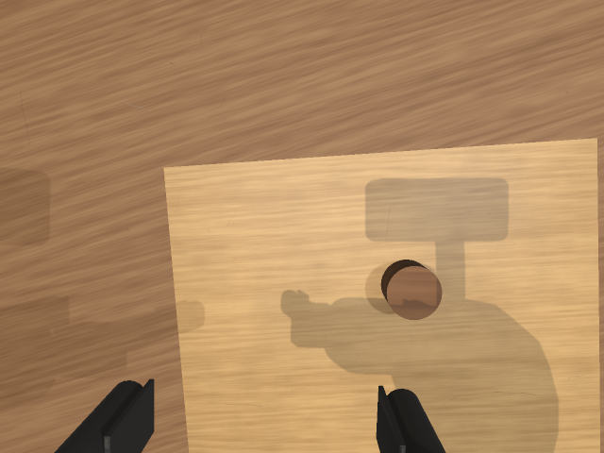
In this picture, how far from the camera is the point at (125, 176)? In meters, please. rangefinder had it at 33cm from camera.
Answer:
0.33
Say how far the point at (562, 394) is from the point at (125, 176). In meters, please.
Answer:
0.369
